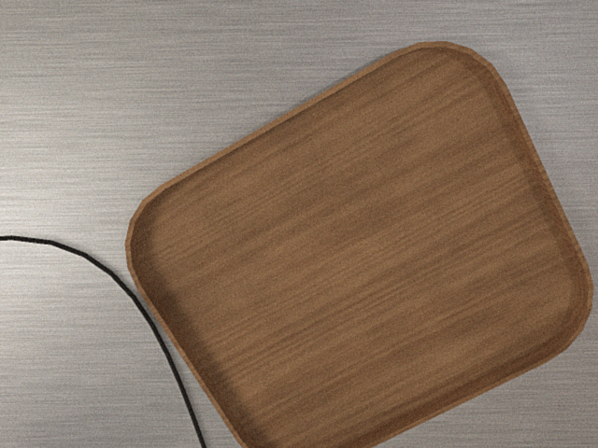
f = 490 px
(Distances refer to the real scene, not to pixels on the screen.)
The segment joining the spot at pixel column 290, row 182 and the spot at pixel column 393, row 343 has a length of 0.148 m.
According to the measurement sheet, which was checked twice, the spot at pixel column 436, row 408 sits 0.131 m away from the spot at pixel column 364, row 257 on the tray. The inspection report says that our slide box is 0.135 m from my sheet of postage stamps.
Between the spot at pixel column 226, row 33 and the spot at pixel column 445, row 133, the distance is 0.167 m.
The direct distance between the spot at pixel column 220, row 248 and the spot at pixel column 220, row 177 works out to 0.053 m.
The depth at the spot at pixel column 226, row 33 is 0.334 m.
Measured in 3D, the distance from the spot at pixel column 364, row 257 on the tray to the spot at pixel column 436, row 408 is 0.131 m.
